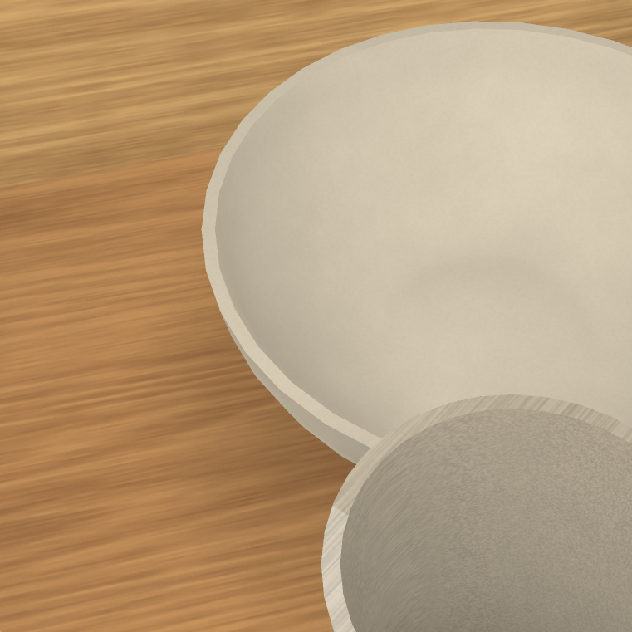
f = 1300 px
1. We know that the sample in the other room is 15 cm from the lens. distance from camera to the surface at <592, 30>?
81.3 cm.
